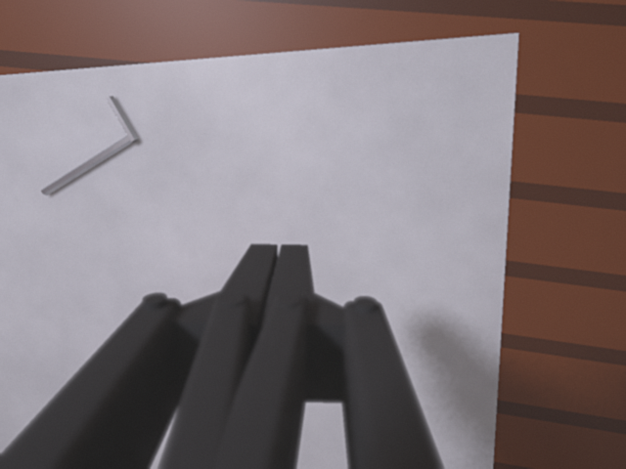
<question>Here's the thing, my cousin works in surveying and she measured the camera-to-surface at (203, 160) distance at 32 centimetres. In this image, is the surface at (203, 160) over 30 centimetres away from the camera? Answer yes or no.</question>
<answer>Yes</answer>
